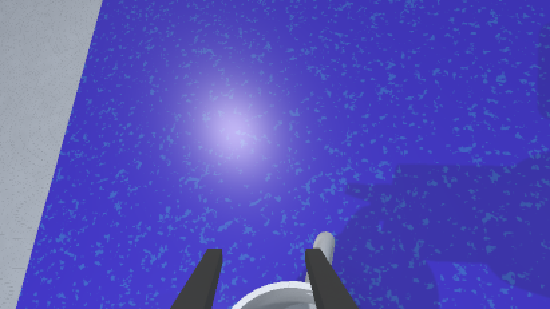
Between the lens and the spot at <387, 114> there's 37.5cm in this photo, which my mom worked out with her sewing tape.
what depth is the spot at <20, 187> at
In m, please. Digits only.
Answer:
1.661
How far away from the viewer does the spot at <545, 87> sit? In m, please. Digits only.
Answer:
0.363
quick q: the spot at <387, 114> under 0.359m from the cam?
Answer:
No
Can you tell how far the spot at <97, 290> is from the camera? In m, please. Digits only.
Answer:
0.332
